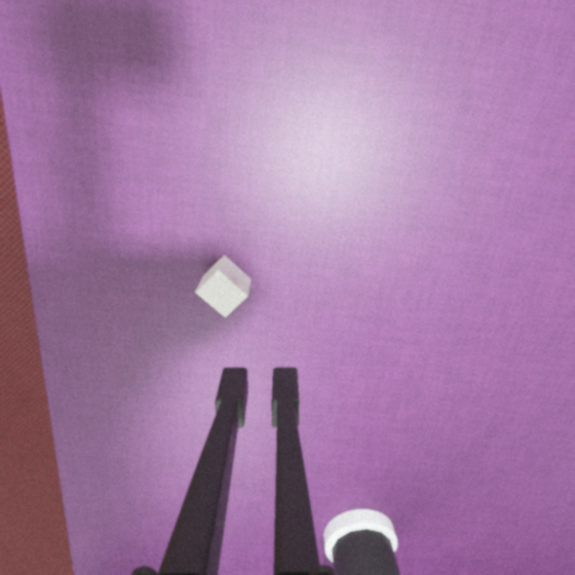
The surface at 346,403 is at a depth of 399 mm.
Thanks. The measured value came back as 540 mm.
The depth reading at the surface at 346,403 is 540 mm.
